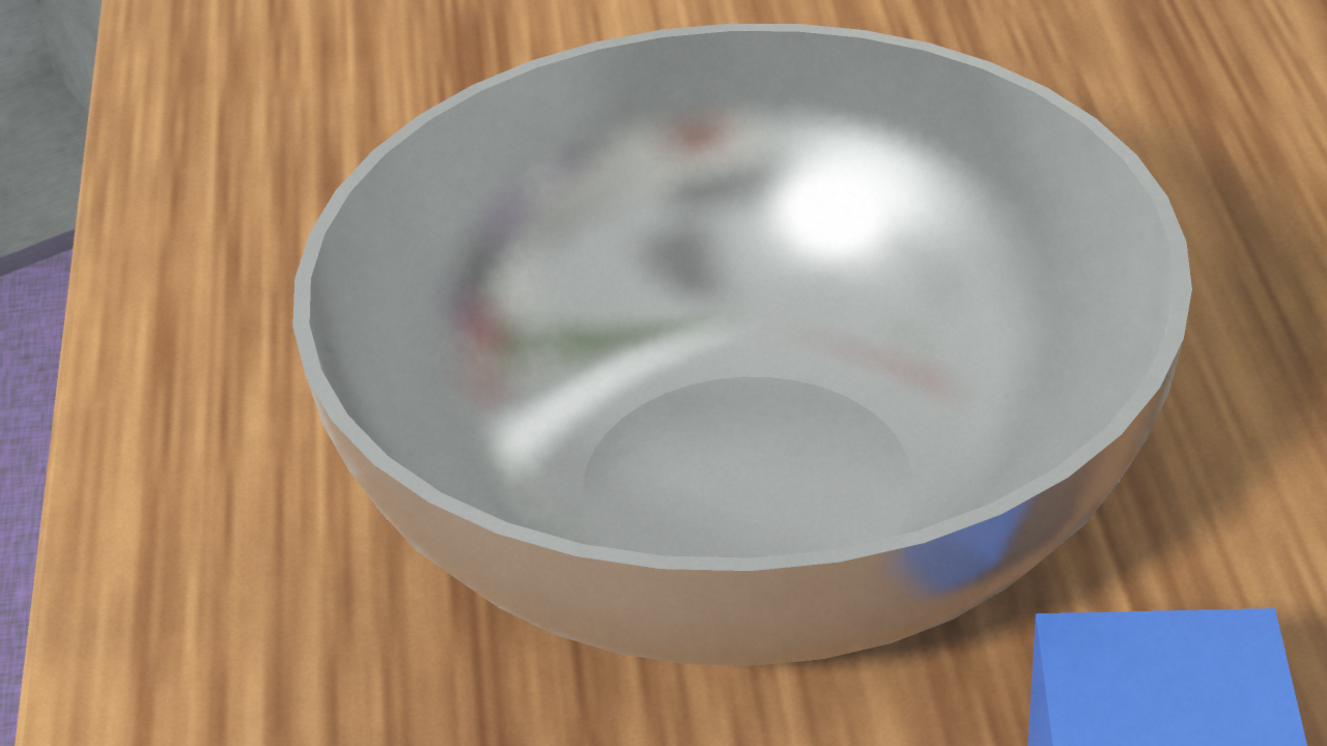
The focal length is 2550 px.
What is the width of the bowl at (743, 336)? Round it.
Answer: ~0.16 m
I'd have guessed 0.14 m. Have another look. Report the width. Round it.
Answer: ~0.16 m
